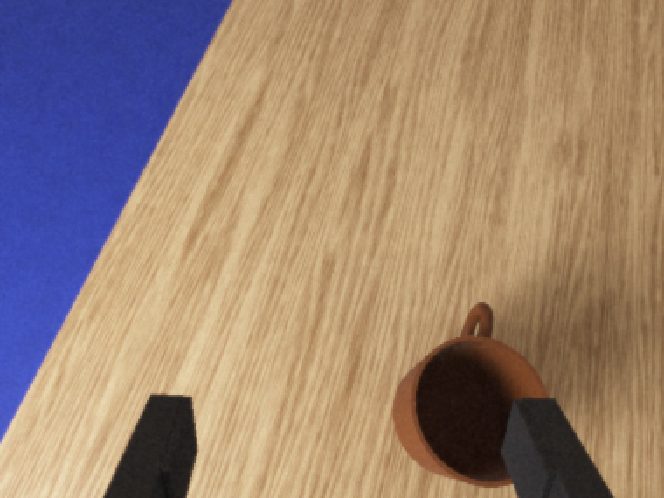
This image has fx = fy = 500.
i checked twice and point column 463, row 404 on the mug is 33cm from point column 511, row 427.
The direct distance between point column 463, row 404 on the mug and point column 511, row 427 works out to 33cm.
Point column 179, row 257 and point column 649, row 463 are 46cm apart.
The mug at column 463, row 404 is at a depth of 45cm.
